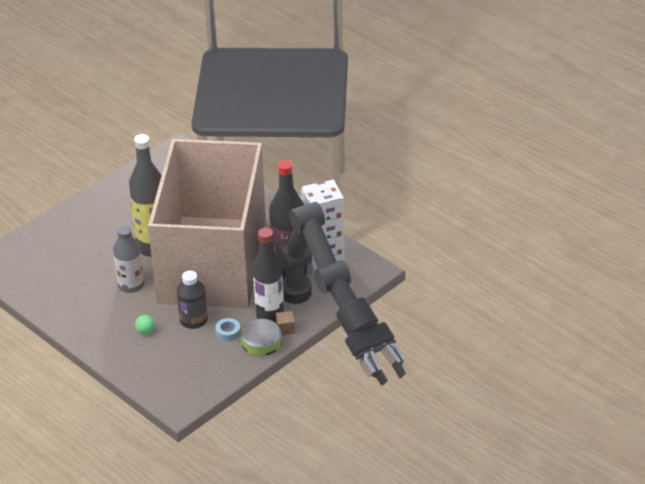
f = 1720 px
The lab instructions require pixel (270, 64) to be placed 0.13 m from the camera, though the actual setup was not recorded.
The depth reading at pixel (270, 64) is 5.13 m.
